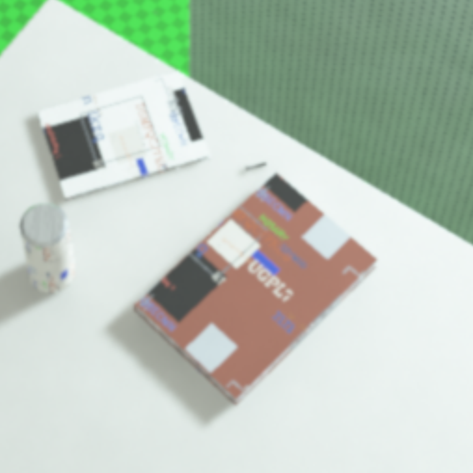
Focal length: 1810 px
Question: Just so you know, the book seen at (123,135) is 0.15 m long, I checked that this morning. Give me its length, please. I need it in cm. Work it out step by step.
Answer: Real size ≈ 15.0 cm (given)
Answer: 15.0 cm
